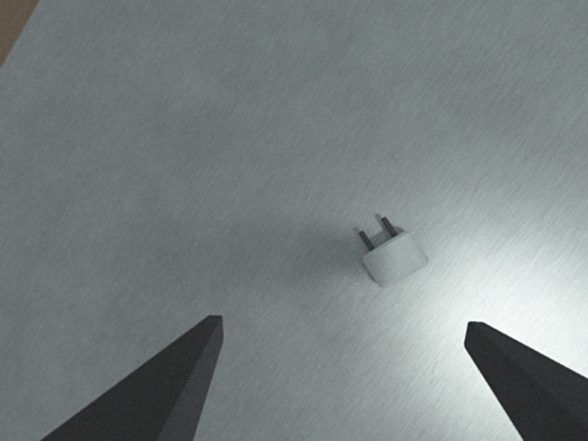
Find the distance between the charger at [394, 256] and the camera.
roughly 213 mm

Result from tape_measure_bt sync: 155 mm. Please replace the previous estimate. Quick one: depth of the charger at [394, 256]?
155 mm

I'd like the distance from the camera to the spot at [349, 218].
roughly 178 mm

